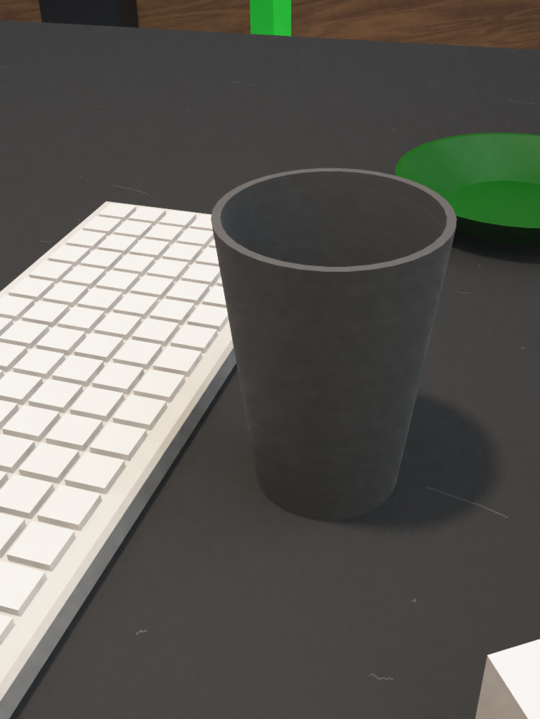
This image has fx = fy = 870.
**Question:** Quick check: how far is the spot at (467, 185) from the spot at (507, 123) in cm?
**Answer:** 14

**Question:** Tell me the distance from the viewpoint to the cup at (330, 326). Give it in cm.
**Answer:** 26.1

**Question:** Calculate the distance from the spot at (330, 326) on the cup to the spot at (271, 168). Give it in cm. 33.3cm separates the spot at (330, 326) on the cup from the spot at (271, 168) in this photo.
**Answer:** 33.3

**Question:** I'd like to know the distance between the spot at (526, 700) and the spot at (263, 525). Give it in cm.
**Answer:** 12.5

